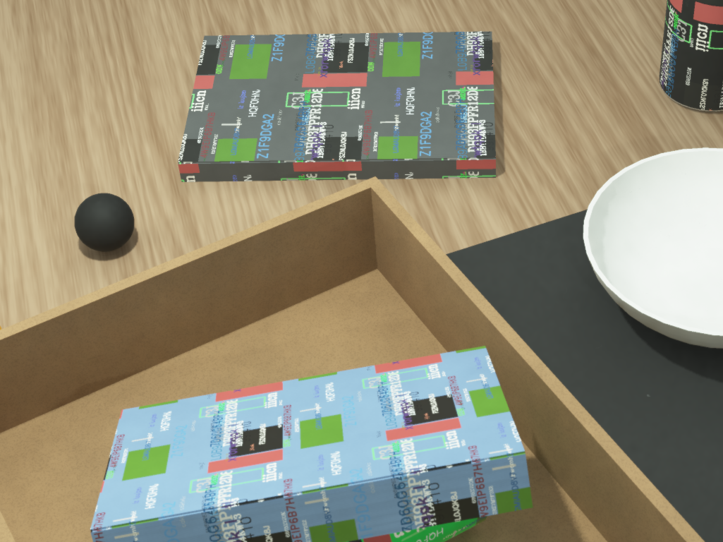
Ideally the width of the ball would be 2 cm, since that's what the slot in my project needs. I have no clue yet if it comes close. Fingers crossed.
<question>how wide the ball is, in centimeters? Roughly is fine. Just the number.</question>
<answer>4</answer>
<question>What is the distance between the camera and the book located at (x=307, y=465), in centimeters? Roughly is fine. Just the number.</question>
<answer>68</answer>
